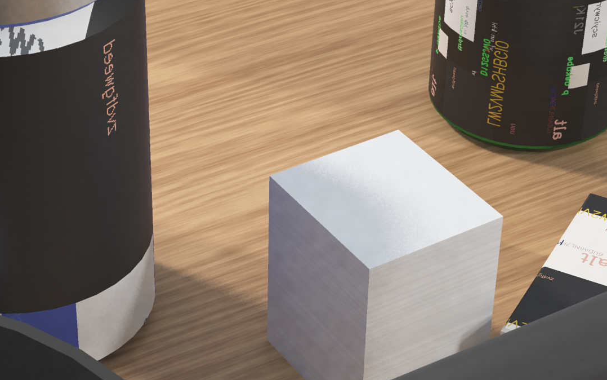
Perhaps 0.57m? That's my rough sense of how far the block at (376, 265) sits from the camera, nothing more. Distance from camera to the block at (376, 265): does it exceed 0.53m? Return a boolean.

False

